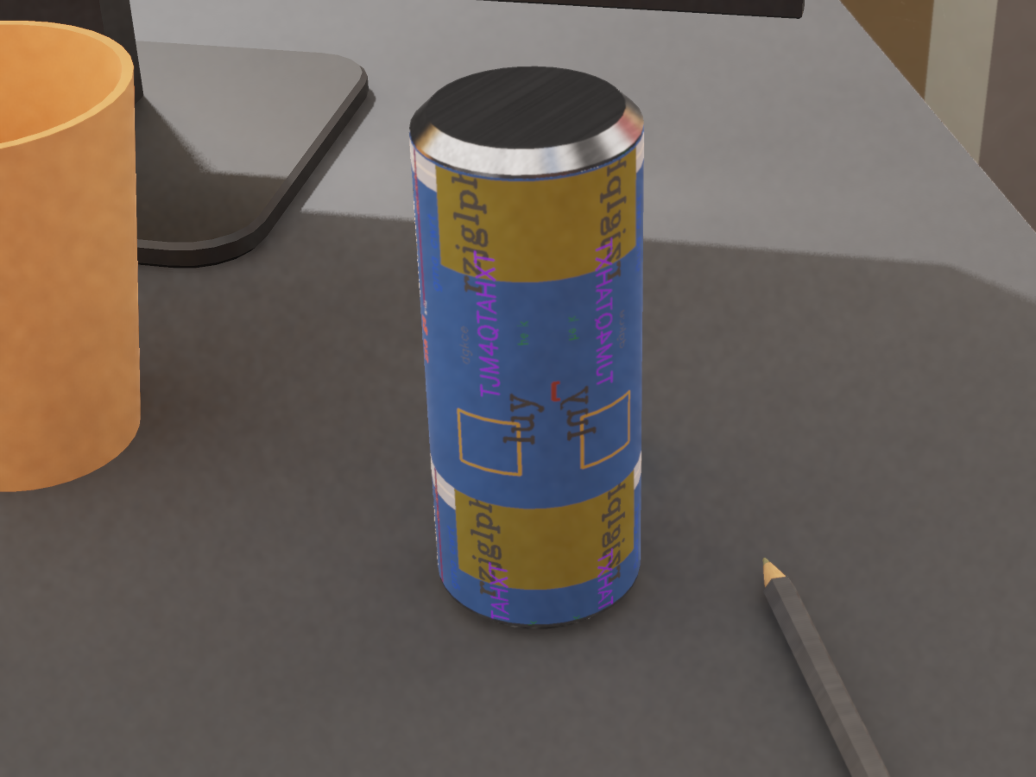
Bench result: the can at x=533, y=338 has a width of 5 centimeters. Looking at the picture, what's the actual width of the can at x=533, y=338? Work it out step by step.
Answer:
Actual size = 5.0 cm (from the question)
No estimate is needed, so the answer is 5.0 cm.
